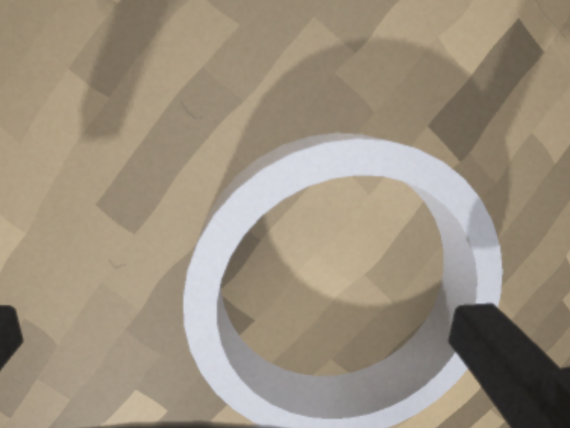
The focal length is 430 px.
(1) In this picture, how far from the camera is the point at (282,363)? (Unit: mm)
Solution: 144 mm or so.
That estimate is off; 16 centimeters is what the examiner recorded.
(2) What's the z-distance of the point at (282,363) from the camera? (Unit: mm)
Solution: From what you told me, 160 mm.
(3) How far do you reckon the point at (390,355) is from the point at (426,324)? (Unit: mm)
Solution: 20 mm
